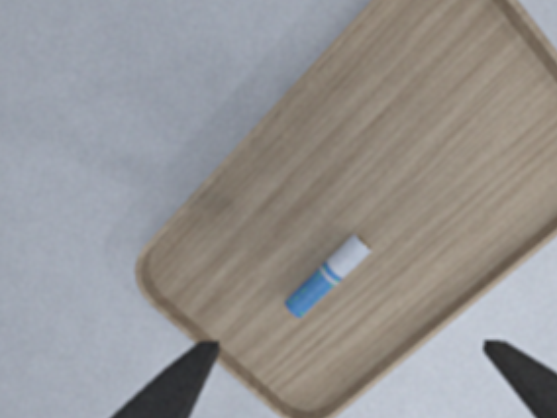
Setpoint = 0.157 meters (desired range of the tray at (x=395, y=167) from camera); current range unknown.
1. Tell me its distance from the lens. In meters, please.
0.174 meters.
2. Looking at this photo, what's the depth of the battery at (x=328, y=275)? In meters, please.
It's roughly 0.173 meters from the lens.
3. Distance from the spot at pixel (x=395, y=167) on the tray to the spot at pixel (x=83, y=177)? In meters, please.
That's roughly 0.135 meters.
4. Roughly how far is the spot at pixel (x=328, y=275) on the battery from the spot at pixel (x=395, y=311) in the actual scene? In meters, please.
I get 0.038 meters.
